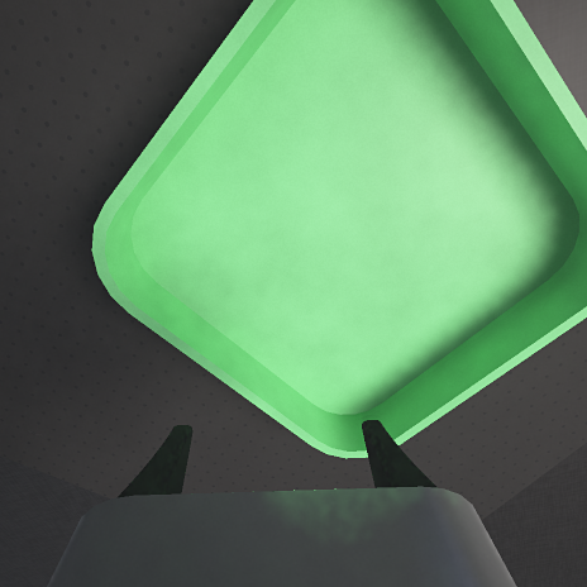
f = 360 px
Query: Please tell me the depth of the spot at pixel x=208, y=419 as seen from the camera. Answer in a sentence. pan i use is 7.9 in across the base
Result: Relative to the camera, the spot at pixel x=208, y=419 sits at a depth of 10.2 in.
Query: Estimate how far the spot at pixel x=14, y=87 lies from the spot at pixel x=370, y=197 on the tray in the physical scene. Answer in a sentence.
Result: The segment joining the spot at pixel x=370, y=197 on the tray and the spot at pixel x=14, y=87 has a length of 7.2 in.
